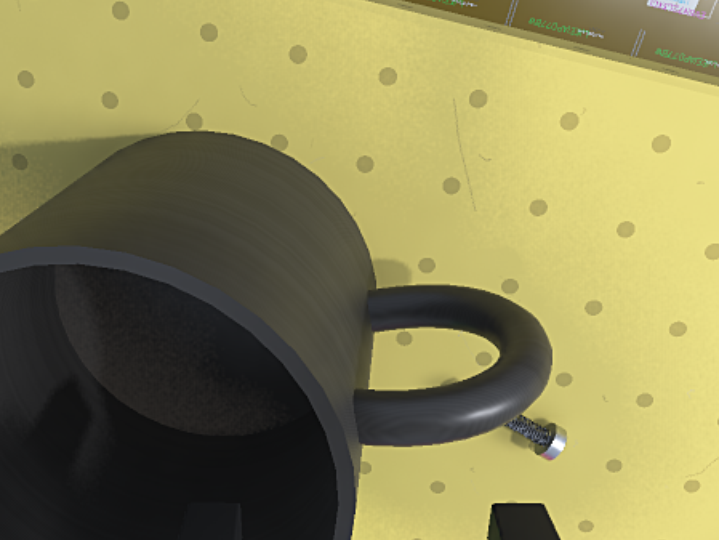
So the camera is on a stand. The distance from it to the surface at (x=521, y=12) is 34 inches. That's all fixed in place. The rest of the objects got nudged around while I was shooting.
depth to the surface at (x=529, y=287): 7 inches
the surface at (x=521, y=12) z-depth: 34 inches
